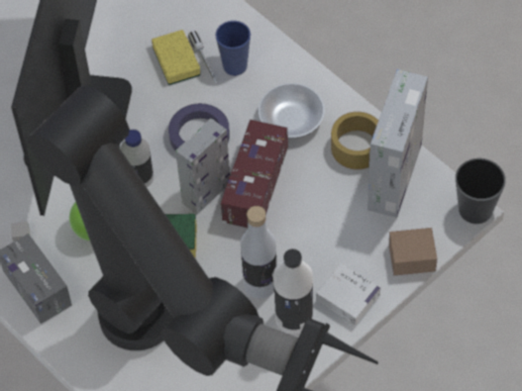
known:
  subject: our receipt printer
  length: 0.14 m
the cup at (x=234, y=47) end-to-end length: 0.1 m
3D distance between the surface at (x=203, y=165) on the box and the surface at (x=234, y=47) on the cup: 0.35 m
